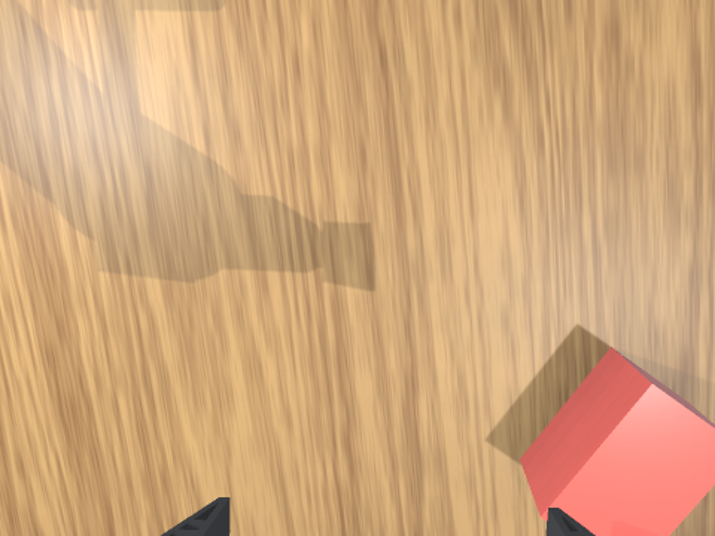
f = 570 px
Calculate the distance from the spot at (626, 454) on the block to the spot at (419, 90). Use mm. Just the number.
196

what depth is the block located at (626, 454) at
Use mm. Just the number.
247

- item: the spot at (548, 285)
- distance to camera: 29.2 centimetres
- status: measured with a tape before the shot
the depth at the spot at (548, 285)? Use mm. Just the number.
292

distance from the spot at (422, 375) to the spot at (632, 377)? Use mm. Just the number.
105

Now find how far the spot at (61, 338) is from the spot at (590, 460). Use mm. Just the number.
278

